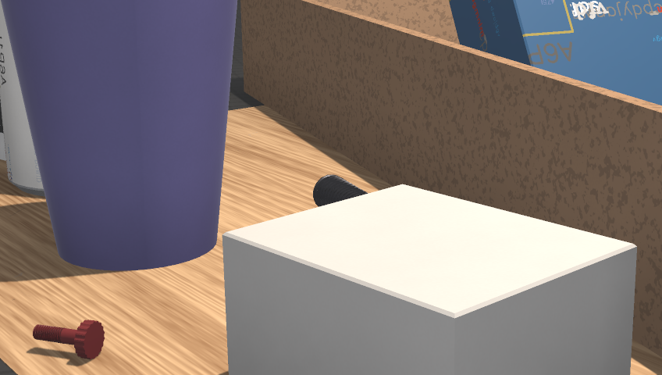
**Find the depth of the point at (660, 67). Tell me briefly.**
Roughly 516 millimeters from the viewpoint.

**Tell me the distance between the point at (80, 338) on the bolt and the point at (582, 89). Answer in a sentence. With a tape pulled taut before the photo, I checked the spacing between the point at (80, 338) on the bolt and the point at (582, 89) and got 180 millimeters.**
It comes to 180 millimeters.

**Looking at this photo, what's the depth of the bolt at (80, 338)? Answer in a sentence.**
That's 354 millimeters.

